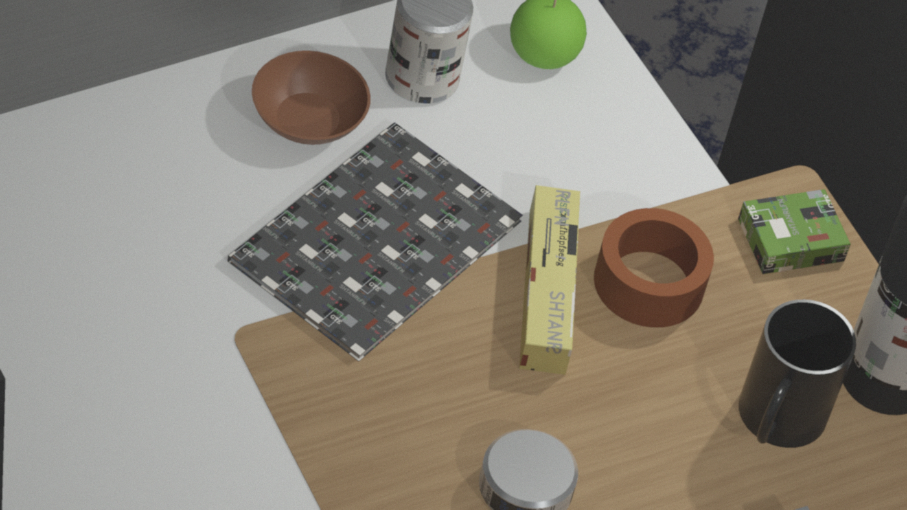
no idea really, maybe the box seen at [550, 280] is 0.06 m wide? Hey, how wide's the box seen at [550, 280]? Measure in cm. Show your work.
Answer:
Depth ≈ 277.8 cm
Opposite edges: (525, 278), (575, 281)
Span in pixels = sqrt((575 - 525)^2 + (281 - 278)^2) = 50 px
Focal length ≈ 3010 px
Real span = depth * span in pixels / focal length = 277.8 * 50 / 3010 = 4.6 cm
